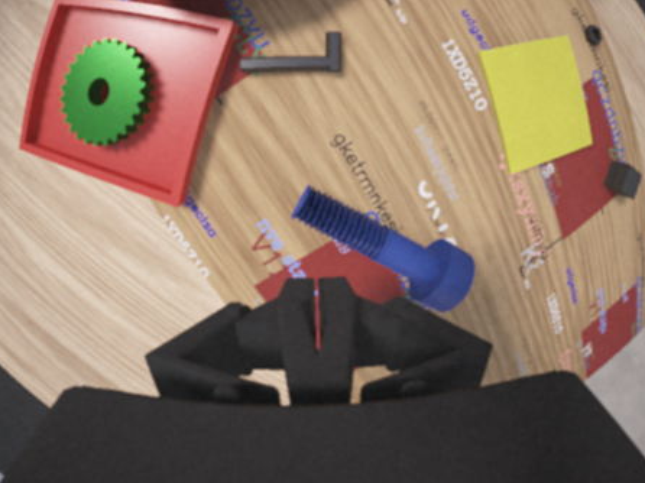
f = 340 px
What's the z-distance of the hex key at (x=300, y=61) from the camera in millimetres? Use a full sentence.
The camera is separated from the hex key at (x=300, y=61) by 155 millimetres.
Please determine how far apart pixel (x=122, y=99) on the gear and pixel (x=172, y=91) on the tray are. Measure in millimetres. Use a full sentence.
As the crow flies, pixel (x=122, y=99) on the gear to pixel (x=172, y=91) on the tray is 29 millimetres.
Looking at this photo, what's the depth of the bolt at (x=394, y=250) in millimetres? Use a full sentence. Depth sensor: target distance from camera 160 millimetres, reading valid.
The z-distance from the camera to the bolt at (x=394, y=250) is 160 millimetres.
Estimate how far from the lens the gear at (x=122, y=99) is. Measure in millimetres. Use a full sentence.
The distance from the camera to the gear at (x=122, y=99) is 141 millimetres.
